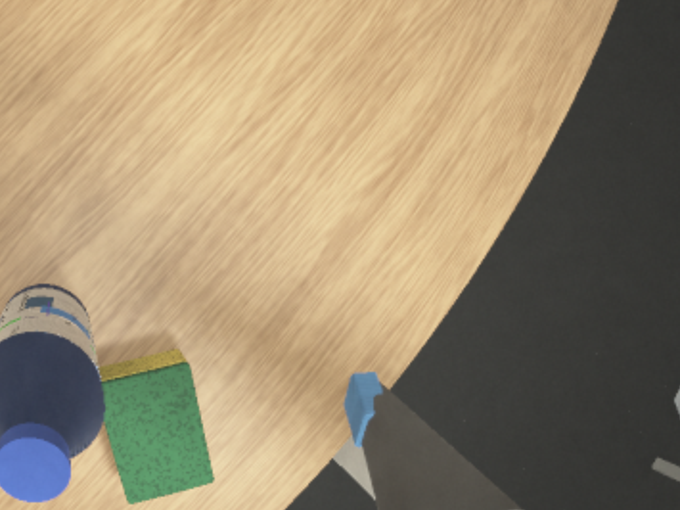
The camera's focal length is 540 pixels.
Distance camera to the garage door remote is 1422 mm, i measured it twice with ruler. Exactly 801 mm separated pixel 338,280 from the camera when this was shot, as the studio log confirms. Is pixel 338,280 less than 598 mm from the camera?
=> No.
